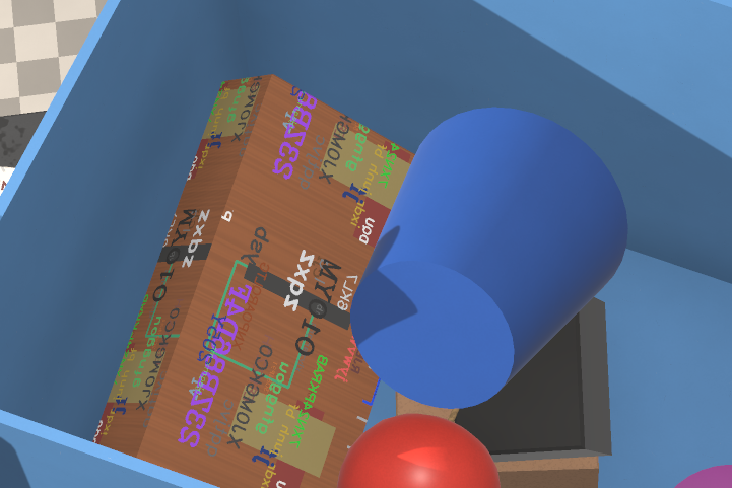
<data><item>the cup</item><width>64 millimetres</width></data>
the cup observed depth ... 749 millimetres
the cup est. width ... 64 millimetres
